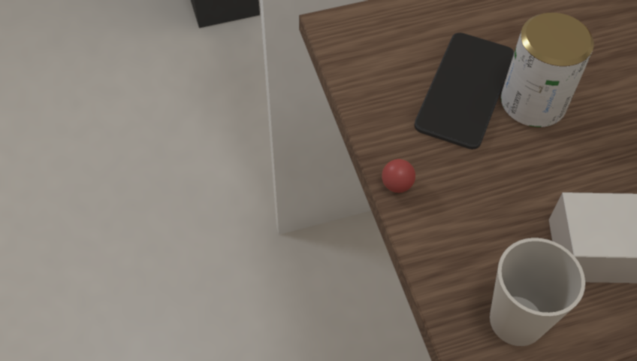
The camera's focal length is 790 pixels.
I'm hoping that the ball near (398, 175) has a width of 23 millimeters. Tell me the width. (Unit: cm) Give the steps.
Depth ≈ 81.0 cm
Endpoints: (381, 175), (415, 175)
Span in pixels = 415 − 381 = 34 px
Physical span = depth × span in pixels / focal length = 81.0 × 34 / 790 = 3.5 cm
